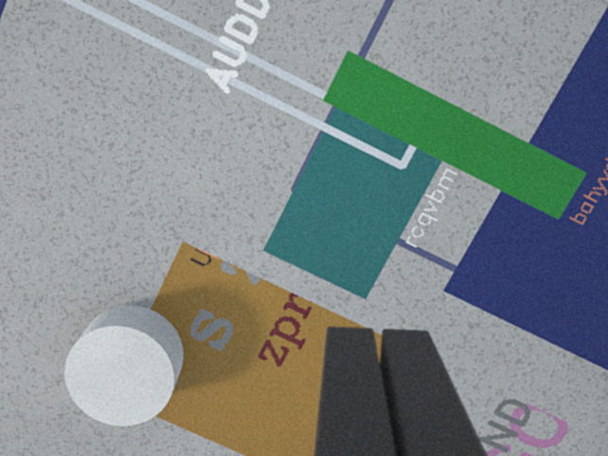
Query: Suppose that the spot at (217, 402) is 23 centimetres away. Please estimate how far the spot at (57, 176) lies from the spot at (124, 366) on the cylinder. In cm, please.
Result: ~5.7 centimetres.
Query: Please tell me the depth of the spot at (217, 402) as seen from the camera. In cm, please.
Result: 23 centimetres.
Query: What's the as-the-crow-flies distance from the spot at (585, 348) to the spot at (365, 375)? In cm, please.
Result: ~17.7 centimetres.
